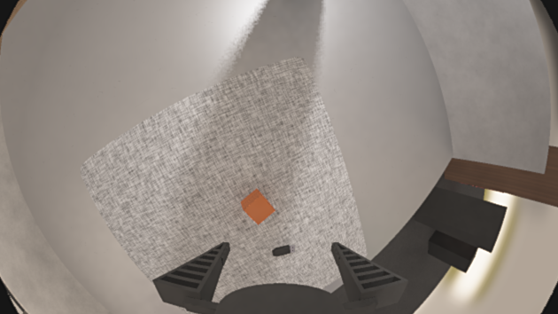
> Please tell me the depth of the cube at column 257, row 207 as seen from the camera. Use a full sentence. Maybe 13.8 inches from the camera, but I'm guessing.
Relative to the camera, the cube at column 257, row 207 sits at a depth of 8.9 inches.
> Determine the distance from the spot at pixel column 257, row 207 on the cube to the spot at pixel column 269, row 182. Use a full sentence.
Between the spot at pixel column 257, row 207 on the cube and the spot at pixel column 269, row 182, the distance is 1.7 inches.
